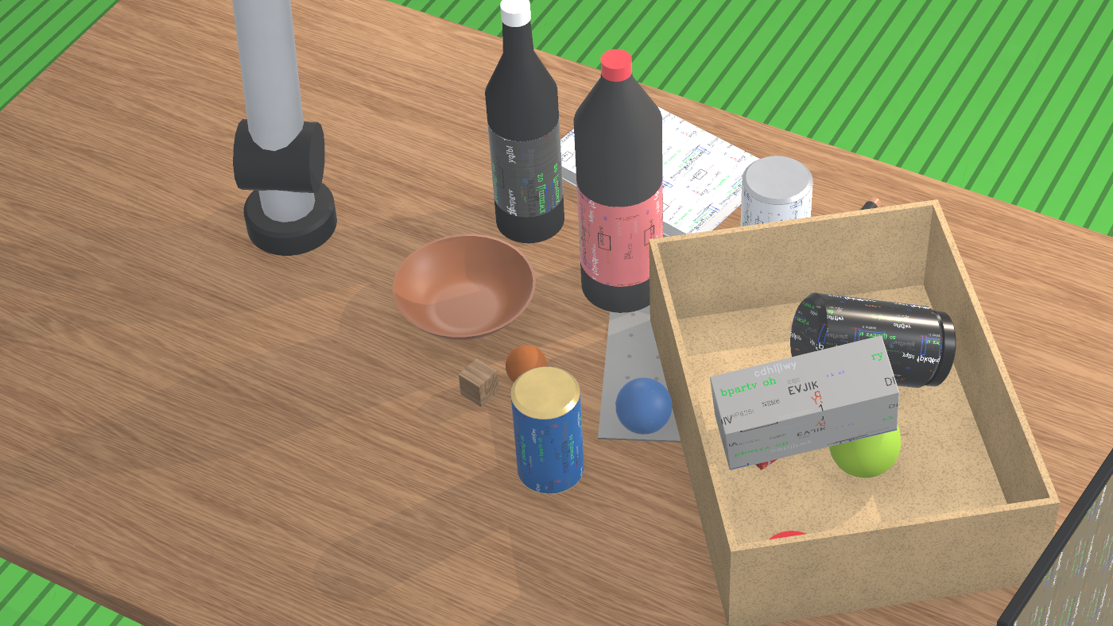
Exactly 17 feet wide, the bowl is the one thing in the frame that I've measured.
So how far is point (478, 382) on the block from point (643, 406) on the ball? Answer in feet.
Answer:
0.6 feet
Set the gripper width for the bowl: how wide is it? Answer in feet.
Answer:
About 0.5 feet, going by the photo. Is 17 feet a typo?
